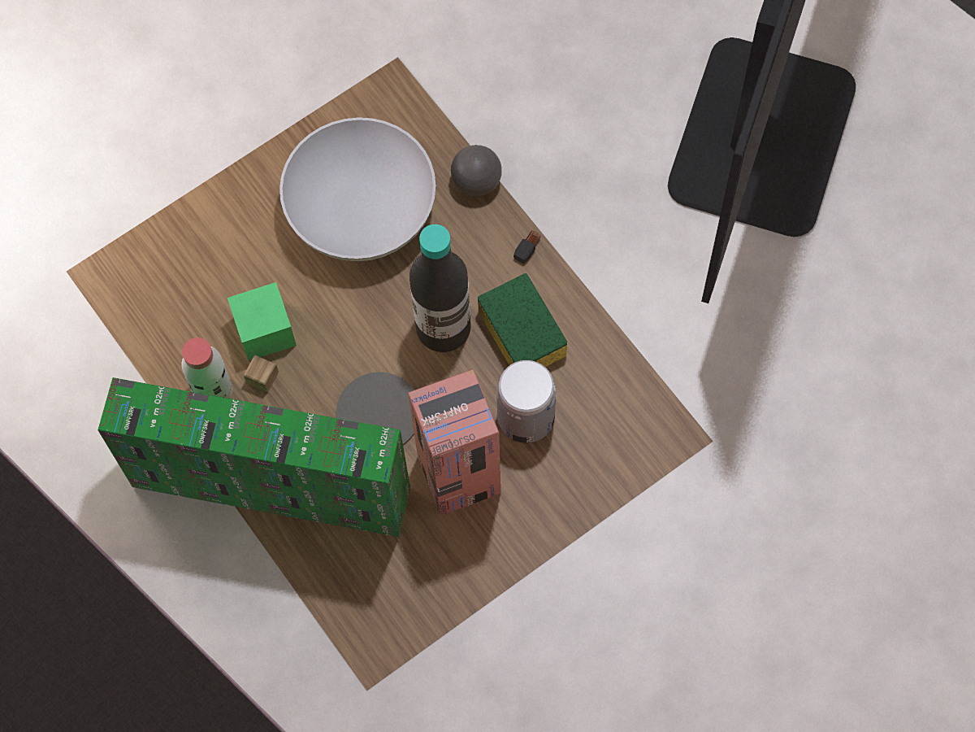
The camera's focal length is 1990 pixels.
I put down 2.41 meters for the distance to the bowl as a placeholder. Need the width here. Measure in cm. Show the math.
Depth ≈ 218.5 cm
Edges: (305, 241), (410, 136)
Span in pixels = √((410 − 305)² + (241 − 136)²) = 148 px
Actual span = depth × span in pixels / focal length = 218.5 × 148 / 1990 = 16.3 cm
